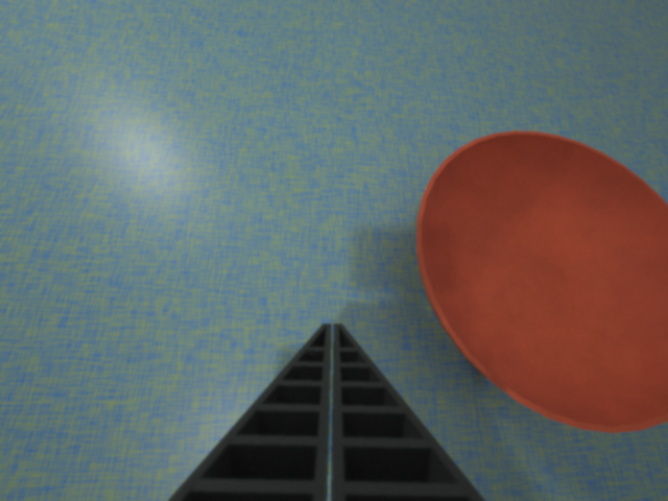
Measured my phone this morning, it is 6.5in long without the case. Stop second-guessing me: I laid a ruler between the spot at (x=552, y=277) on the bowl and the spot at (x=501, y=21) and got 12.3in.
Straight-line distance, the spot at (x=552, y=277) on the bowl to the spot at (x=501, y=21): 12.3in.
